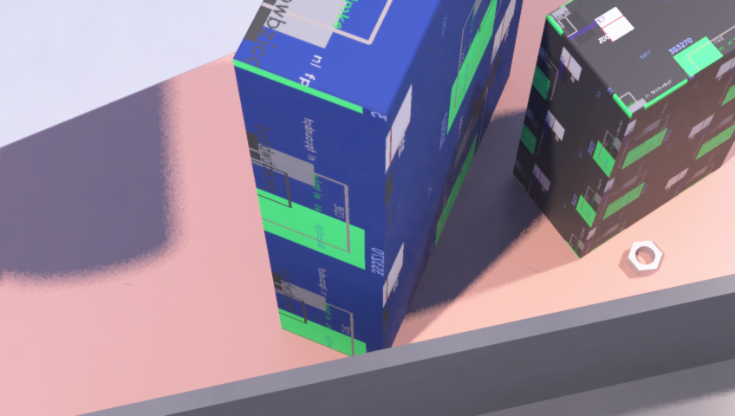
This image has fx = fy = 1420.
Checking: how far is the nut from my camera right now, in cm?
~76.3 cm.
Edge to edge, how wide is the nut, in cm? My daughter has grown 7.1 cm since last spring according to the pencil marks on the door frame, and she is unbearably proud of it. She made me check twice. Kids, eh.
~1.6 cm.
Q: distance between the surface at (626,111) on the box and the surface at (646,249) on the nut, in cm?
~16.7 cm.
